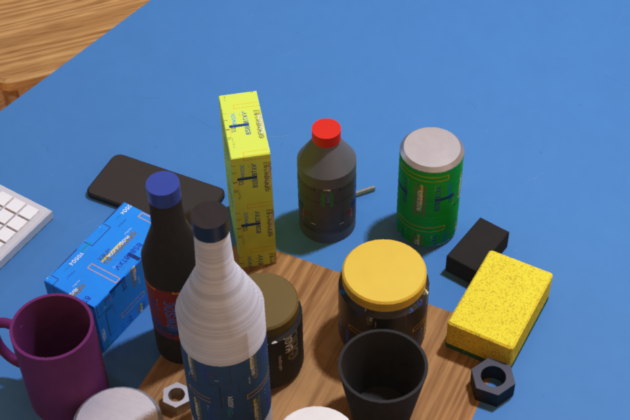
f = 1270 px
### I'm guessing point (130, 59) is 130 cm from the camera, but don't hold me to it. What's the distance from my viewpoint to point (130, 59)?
158.1 cm

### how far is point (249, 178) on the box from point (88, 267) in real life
18.3 cm

